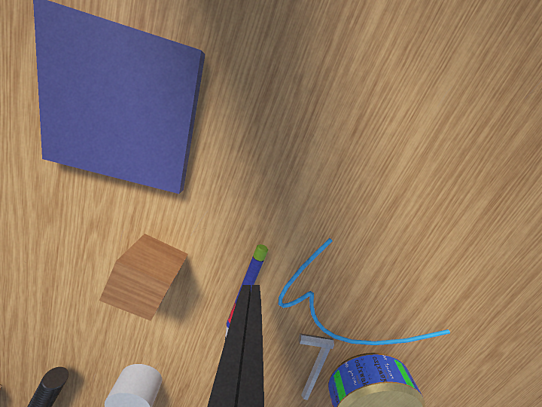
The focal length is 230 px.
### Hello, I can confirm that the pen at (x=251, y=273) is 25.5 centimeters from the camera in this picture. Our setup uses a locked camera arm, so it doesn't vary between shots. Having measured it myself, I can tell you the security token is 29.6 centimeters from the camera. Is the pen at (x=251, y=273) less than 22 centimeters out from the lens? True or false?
false

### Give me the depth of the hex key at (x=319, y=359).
31 centimeters

